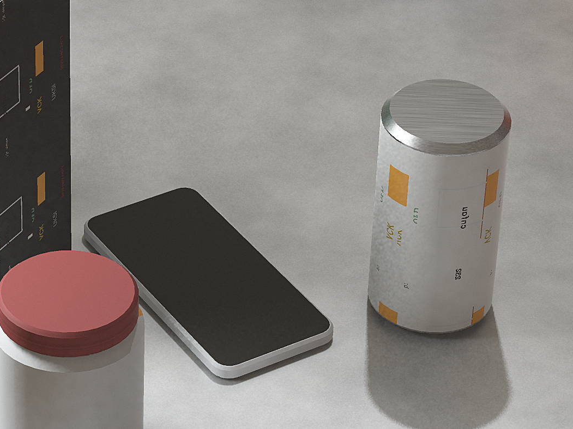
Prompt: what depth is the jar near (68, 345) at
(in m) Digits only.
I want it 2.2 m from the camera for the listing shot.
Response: 1.26

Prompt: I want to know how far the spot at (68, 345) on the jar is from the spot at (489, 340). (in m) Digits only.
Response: 0.27

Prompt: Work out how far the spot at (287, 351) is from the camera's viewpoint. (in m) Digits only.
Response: 1.41

